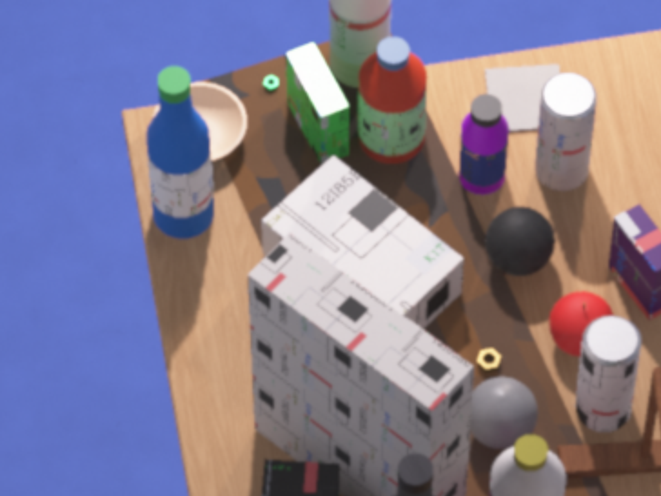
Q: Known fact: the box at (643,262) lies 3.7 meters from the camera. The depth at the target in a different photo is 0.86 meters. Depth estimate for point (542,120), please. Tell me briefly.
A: It's 3.76 meters away.
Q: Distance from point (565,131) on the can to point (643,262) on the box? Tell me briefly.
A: I get 0.16 meters.
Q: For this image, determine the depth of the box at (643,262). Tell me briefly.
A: I'll go with the given 3.7 meters.
